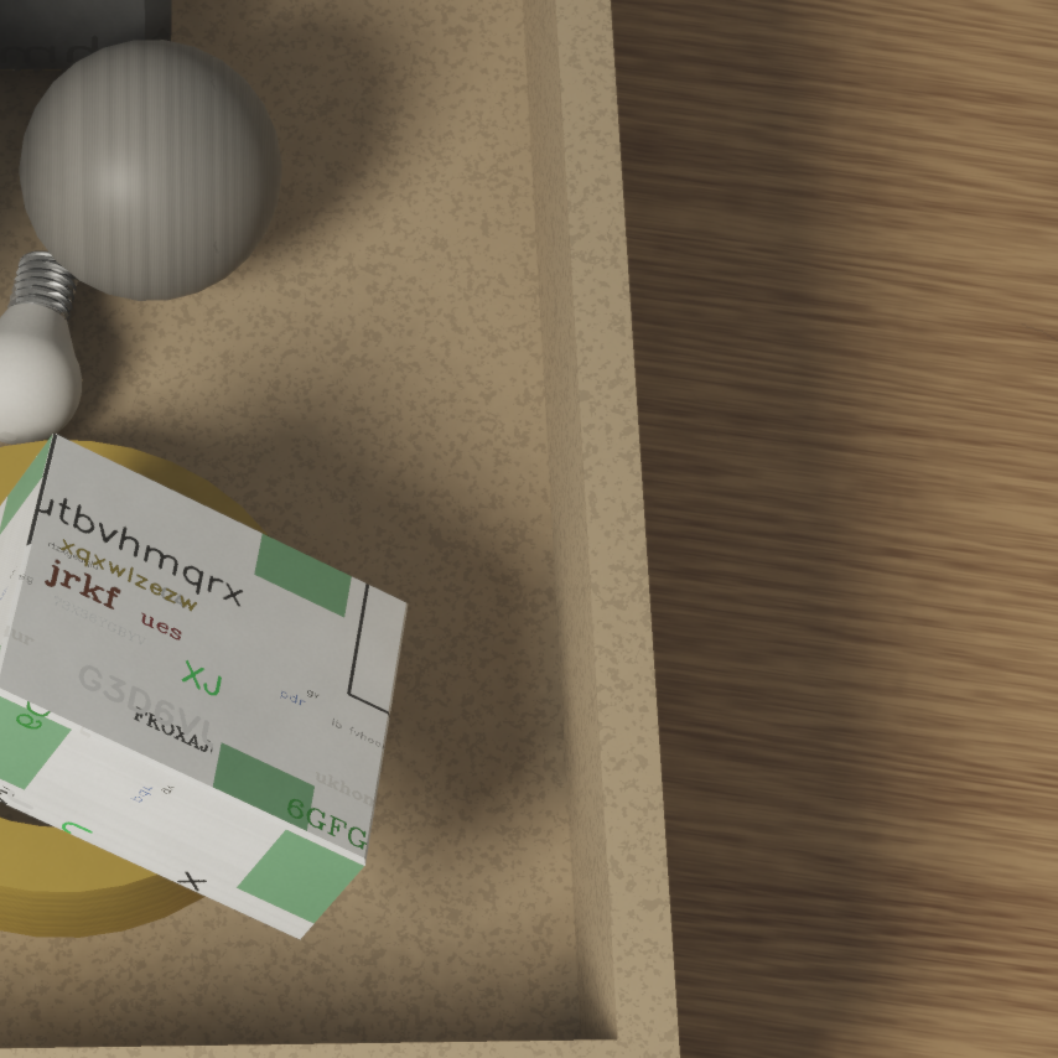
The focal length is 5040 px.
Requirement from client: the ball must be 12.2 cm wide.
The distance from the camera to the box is 99 cm.
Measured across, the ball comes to 5.6 cm.
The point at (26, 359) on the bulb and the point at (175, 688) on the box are 12 cm apart.
